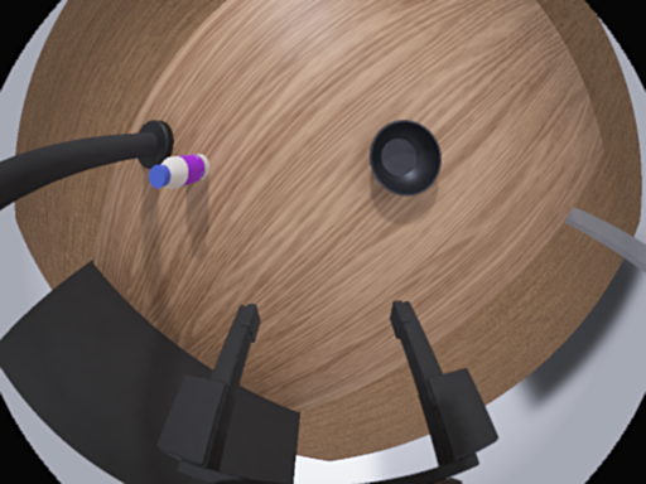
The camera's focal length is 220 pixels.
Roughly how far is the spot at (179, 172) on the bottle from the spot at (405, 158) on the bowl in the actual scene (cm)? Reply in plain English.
It's about 32.6 centimetres.
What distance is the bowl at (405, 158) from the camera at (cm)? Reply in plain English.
Estimated at 30.6 centimetres.
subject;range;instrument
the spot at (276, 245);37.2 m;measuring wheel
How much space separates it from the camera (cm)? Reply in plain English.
Roughly 37.2 centimetres. The 37.2 m figure must have the wrong number or unit.
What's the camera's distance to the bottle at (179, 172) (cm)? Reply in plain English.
Approximately 24.3 centimetres.
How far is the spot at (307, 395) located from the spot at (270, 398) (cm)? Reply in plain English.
roughly 13.7 centimetres
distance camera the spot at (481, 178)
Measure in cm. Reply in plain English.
Close to 31.4 centimetres.
